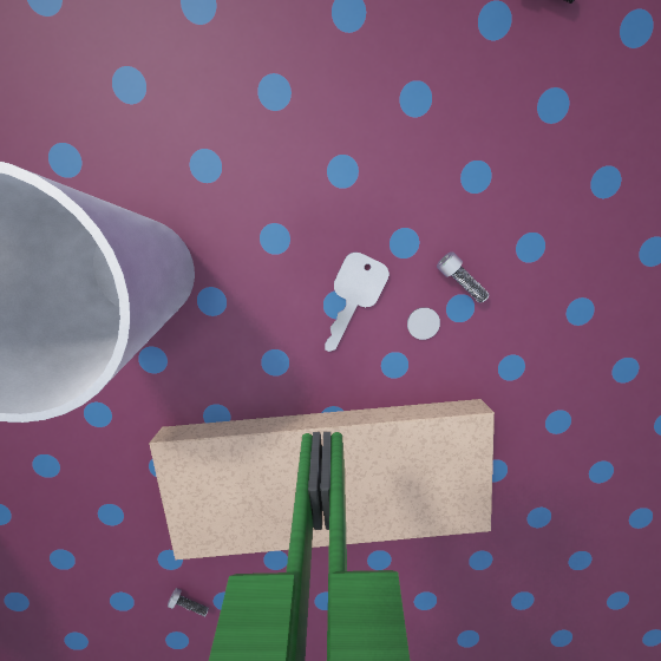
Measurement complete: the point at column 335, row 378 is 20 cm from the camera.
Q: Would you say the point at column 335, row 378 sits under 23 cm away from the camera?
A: yes
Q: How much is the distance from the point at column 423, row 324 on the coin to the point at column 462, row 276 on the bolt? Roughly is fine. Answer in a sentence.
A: The 3D distance between the point at column 423, row 324 on the coin and the point at column 462, row 276 on the bolt comes to 3 cm.
